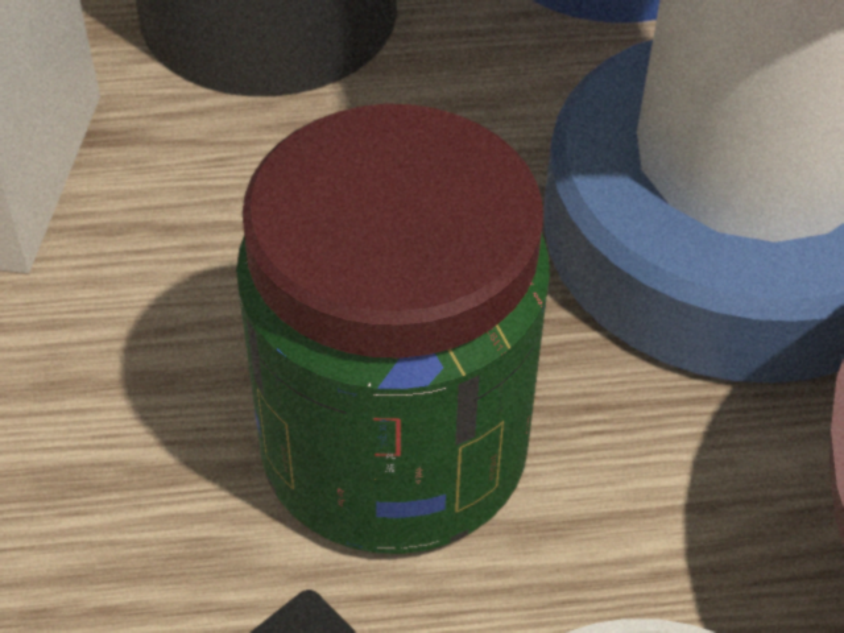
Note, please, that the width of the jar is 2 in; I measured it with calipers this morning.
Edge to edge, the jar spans 2 in.
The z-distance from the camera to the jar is 8.8 in.
